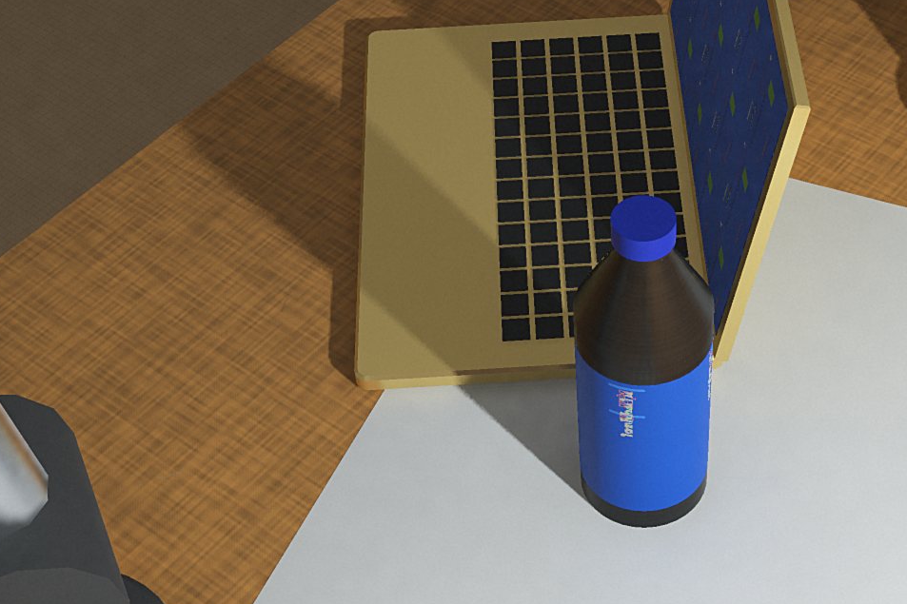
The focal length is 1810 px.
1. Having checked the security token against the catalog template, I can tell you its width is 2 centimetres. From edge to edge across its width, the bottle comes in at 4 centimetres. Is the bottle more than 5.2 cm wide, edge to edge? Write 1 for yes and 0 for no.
0
